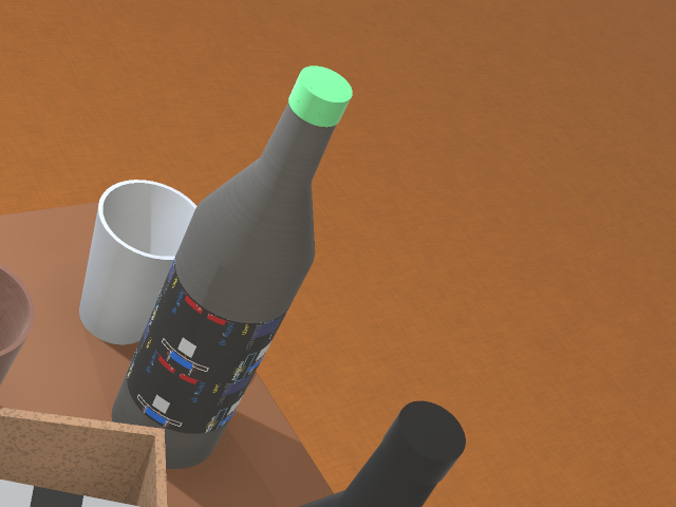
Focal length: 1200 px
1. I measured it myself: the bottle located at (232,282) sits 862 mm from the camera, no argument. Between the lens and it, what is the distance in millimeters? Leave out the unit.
862
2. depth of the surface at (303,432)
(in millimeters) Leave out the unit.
2172
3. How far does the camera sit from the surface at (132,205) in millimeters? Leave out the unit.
1062
